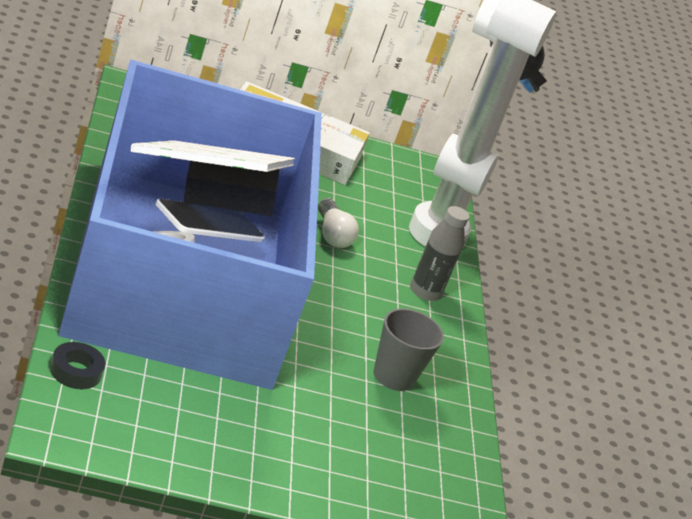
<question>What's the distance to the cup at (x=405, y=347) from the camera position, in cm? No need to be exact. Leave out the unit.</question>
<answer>204</answer>
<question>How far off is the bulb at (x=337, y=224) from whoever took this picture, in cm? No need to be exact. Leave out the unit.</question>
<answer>227</answer>
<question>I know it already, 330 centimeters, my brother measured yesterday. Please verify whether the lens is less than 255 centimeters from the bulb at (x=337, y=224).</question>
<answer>Nope</answer>
